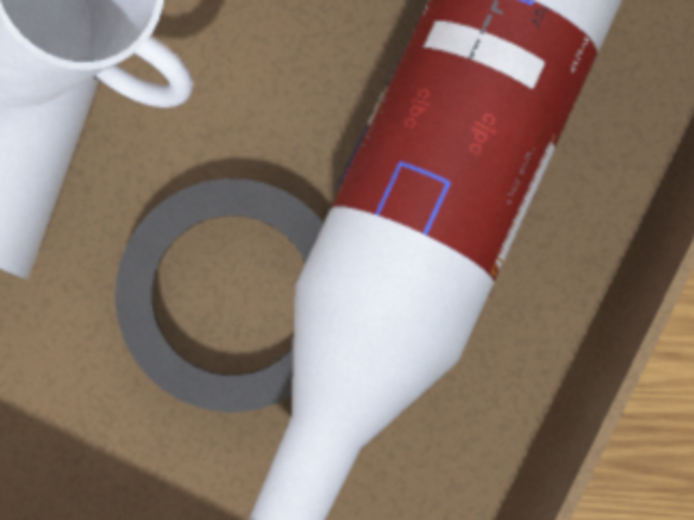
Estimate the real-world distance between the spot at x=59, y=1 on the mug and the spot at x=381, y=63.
0.164 m
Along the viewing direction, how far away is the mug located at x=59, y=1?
1.057 m
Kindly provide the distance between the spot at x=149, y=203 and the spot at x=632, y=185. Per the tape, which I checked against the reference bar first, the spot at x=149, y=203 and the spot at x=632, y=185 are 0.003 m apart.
About 0.233 m, going by the photo. Is 0.003 m a typo?
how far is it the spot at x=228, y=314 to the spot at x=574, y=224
0.172 m
